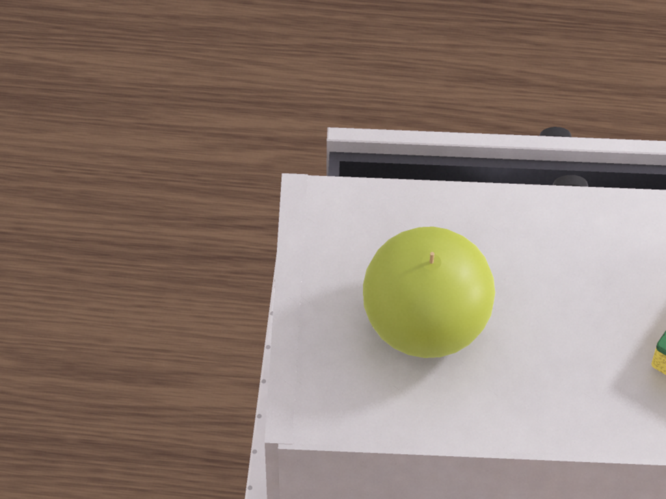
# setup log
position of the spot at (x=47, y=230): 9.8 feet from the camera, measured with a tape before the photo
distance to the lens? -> The stated value is 9.8 feet.
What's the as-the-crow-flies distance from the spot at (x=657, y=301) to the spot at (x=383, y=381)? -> It comes to 0.6 feet.
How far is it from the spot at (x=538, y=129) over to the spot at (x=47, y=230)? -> I get 2.2 feet.
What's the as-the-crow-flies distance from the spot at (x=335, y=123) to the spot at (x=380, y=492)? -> It comes to 5.4 feet.
